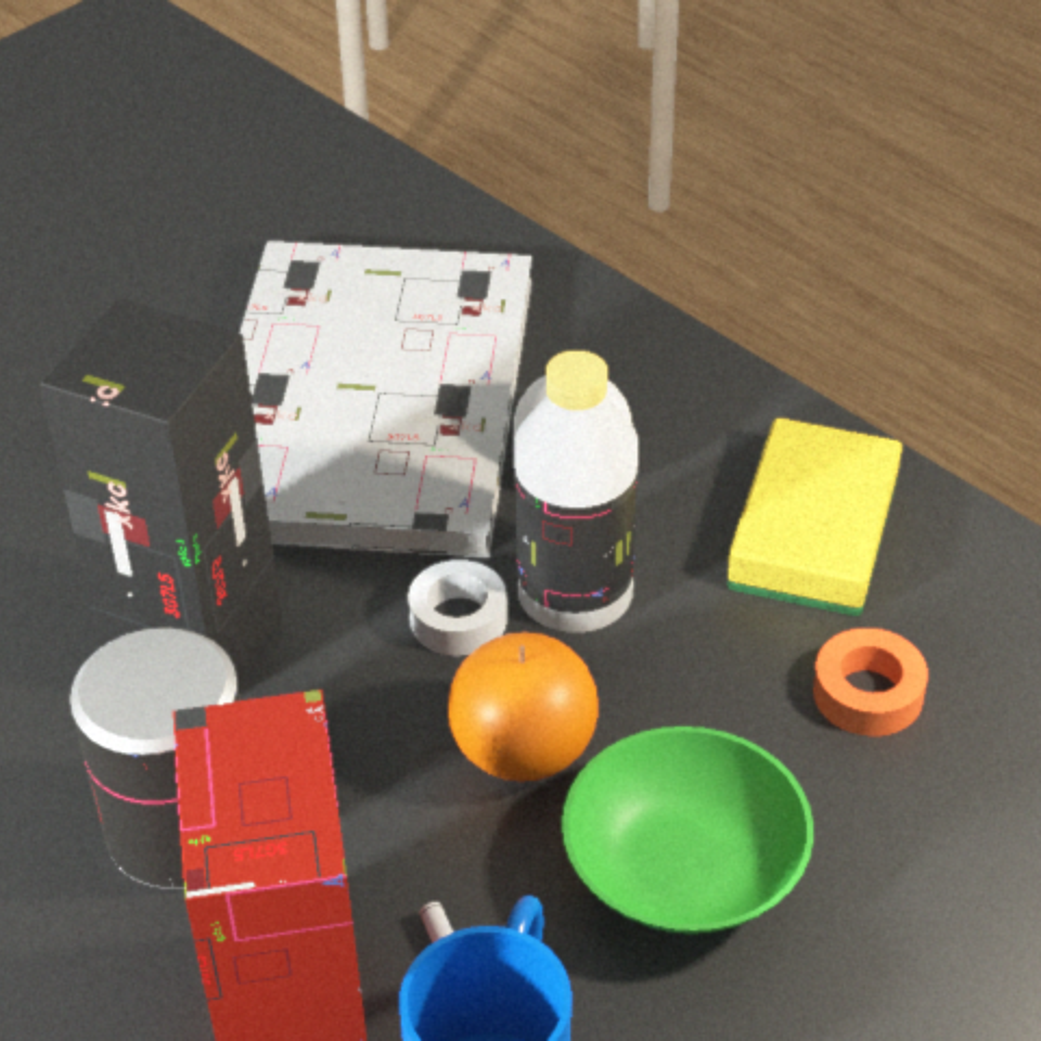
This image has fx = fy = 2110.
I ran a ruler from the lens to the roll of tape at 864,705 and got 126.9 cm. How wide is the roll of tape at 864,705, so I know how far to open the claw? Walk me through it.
Depth = 126.9 cm (as stated)
Edges: (814, 682), (924, 682)
Span in pixels = 924 - 814 = 110 px
Real span = depth × span in pixels / focal length = 126.9 × 110 / 2110 = 6.6 cm
